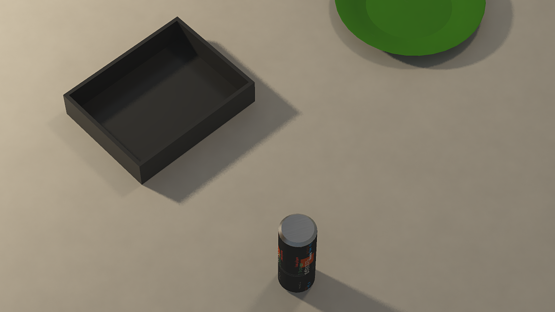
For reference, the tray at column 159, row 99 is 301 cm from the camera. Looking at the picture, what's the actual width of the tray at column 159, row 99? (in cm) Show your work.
Depth ≈ 301.0 cm (your figure)
Edges: (98, 143), (219, 53)
Apparent size = √((219 - 98)² + (143 - 53)²) = 151 px
Focal length ≈ 1410 px
Real size = depth × apparent size / focal length = 301.0 × 151 / 1410 = 32.2 cm
